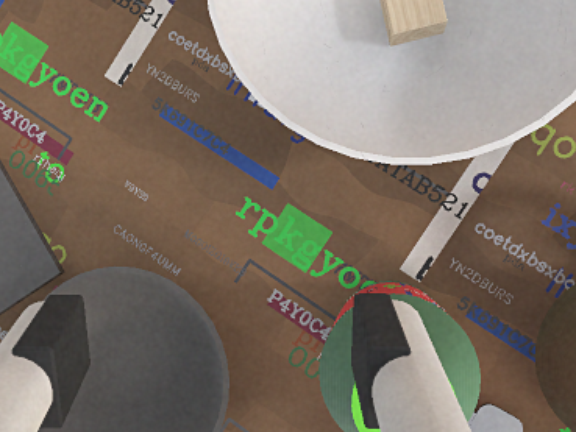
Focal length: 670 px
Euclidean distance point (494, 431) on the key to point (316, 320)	10.2 centimetres
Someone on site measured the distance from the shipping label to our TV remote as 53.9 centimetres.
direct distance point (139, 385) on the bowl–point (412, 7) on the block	24 centimetres
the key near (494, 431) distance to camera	33.6 centimetres
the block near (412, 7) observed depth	32.8 centimetres
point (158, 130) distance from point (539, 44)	19.8 centimetres
